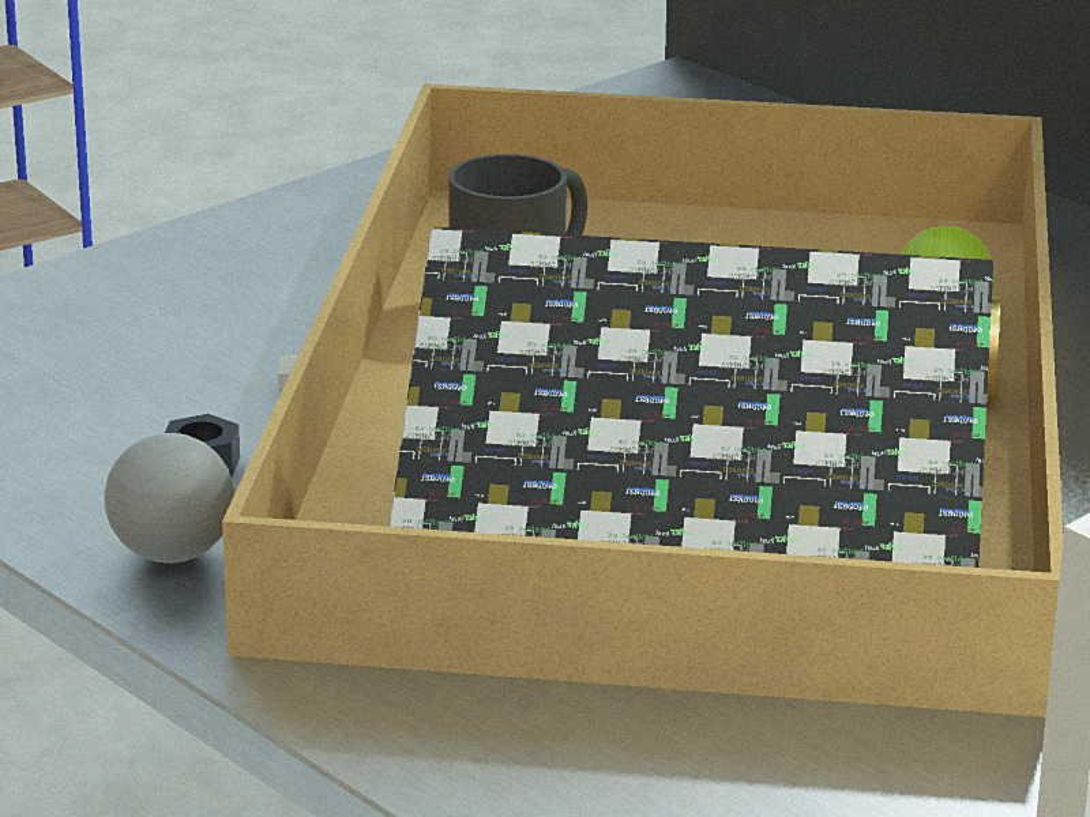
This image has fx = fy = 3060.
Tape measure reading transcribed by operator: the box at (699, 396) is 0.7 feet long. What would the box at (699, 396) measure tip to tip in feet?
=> It's 0.7 feet, as stated.
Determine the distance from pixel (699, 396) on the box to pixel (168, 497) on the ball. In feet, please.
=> Straight line: 0.7 feet.
